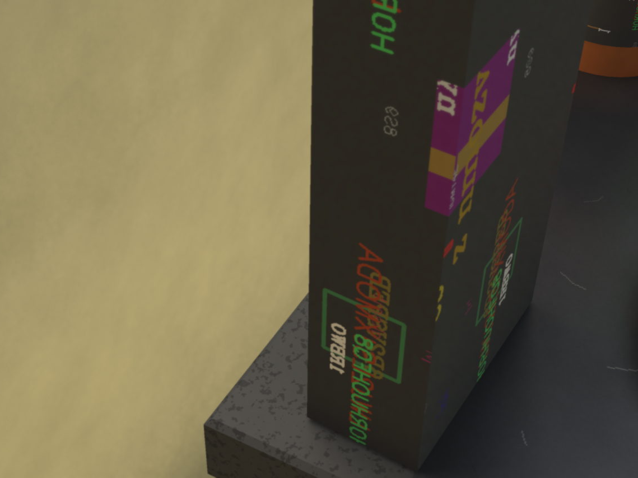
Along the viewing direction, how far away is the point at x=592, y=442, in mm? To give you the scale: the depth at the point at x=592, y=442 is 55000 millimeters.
I think there's been a mix-up: it looks like 347 millimeters, not 55000 millimeters.
